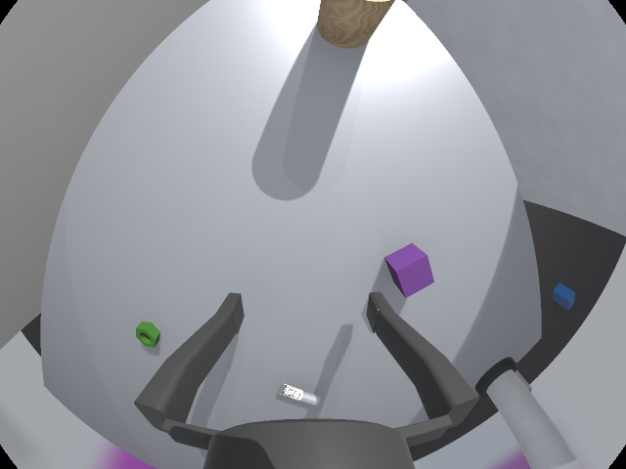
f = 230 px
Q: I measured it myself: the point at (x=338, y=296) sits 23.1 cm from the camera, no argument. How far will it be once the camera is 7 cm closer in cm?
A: 16.1 cm.
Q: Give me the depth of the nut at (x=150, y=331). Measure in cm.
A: Roughly 22.1 cm.
